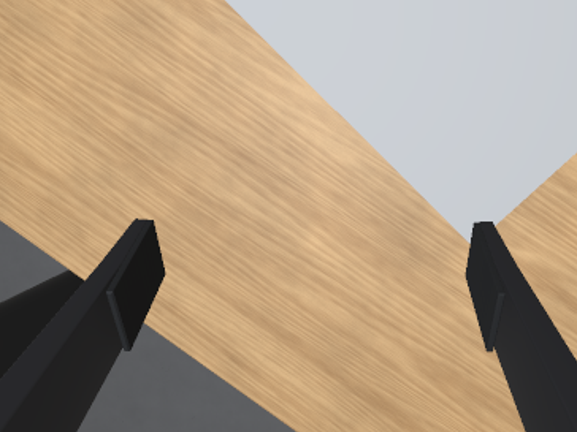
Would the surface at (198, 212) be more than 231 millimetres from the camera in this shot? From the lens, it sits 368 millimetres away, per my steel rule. yep
